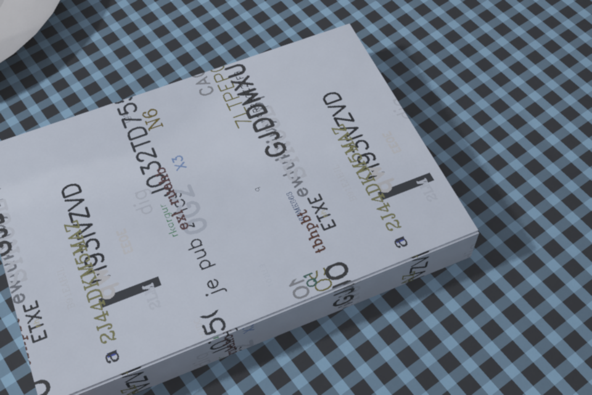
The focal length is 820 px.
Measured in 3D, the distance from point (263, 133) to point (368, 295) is 8.9 centimetres.
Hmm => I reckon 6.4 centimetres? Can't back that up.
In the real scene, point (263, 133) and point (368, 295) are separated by 8.9 centimetres, point to point.
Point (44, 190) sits 36.4 centimetres from the camera.
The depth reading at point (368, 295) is 35.6 centimetres.
